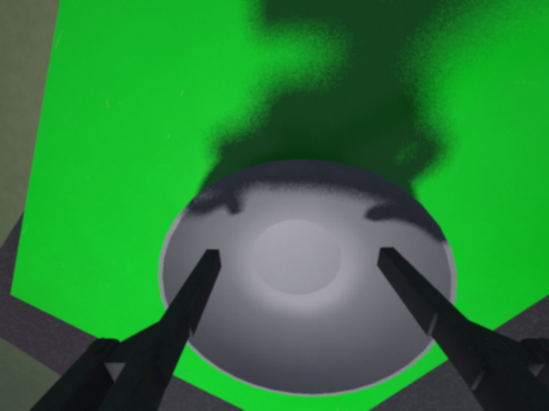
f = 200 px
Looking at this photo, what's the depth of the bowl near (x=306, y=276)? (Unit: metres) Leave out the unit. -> 0.188
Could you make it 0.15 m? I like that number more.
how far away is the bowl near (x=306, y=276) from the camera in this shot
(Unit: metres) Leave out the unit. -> 0.188
